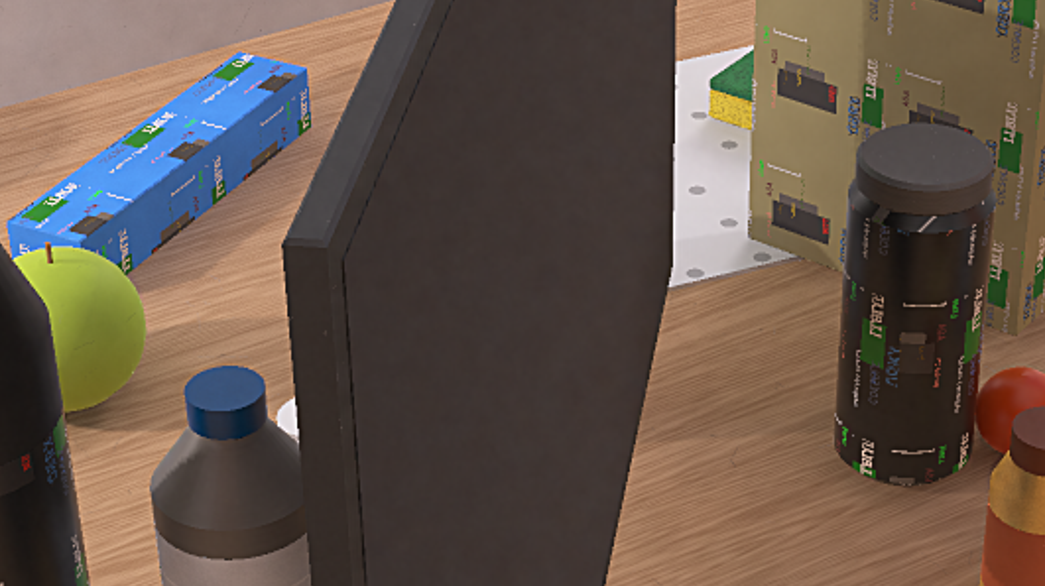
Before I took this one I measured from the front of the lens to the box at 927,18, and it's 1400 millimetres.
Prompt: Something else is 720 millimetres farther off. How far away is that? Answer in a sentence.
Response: Going by the figure you gave, it's 2120 millimetres.

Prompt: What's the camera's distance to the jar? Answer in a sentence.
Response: Measured from the camera, the jar is 1277 millimetres away.

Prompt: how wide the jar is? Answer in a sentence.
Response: The width across the jar works out to 73 millimetres.

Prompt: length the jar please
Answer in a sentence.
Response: The overall length of the jar works out to 196 millimetres.

